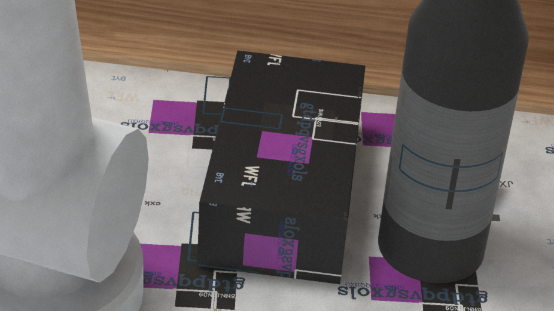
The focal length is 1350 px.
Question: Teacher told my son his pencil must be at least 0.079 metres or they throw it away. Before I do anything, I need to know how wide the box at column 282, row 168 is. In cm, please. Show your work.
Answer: Distance ≈ 92.7 cm
Endpoints: (210, 158), (352, 174)
Span in the image = √((352 - 210)² + (174 - 158)²) = 143 px
Real span = distance · span in the image / focal length = 92.7 · 143 / 1350 = 9.8 cm
